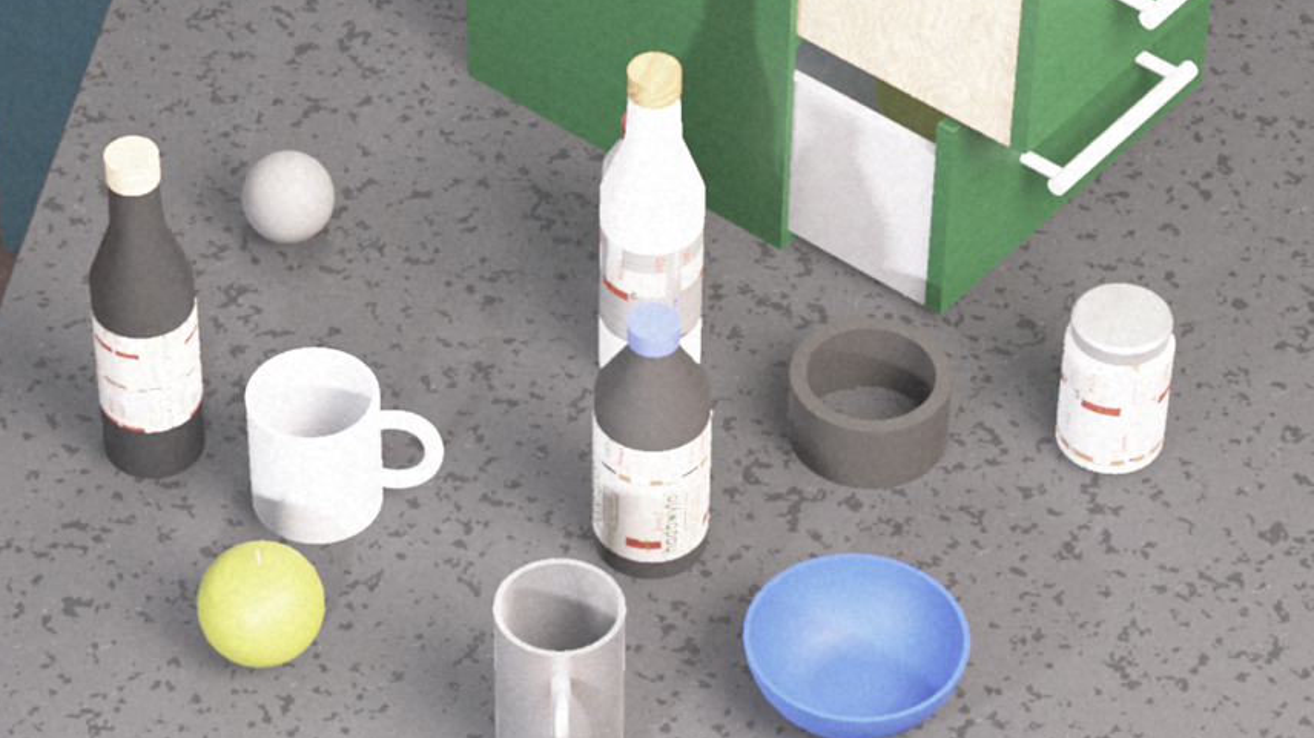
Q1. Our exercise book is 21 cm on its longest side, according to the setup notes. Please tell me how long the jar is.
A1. Approximately 11 cm.

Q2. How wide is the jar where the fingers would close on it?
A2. Approximately 6 cm.

